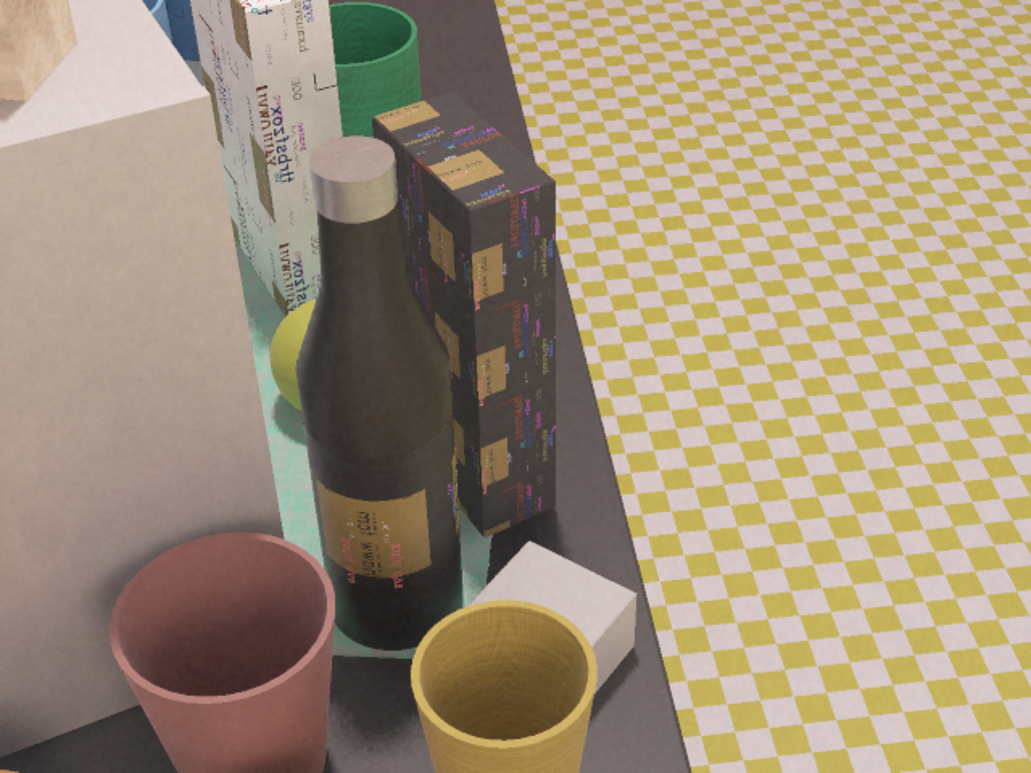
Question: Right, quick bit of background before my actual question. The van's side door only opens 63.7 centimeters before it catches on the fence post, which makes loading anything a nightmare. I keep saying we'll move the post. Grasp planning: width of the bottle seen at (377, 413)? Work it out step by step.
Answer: Distance ≈ 58.8 cm
Opposite edges: (299, 398), (451, 388)
Span in pixels = √((451 − 299)² + (398 − 388)²) = 152 px
Focal length ≈ 1520 px
Real span = distance × span in pixels ÷ focal length = 58.8 × 152 ÷ 1520 = 5.9 cm
